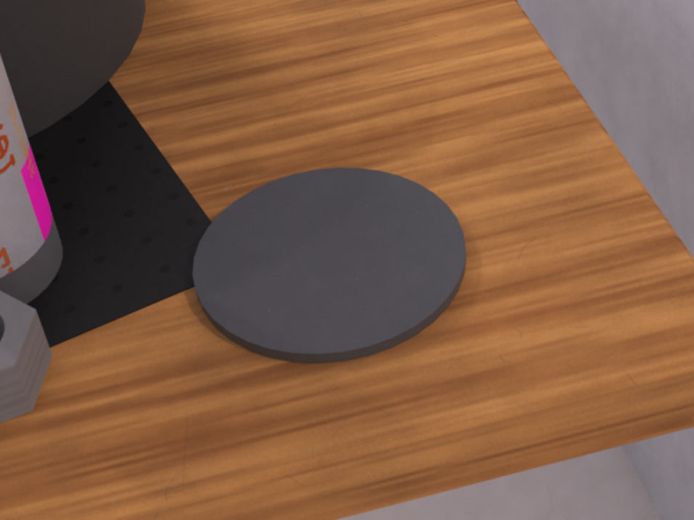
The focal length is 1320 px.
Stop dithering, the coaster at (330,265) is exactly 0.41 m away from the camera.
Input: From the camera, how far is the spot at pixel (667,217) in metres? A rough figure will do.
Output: 1.08
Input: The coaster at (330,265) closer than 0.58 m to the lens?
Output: yes
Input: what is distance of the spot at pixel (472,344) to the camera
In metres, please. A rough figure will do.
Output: 0.39
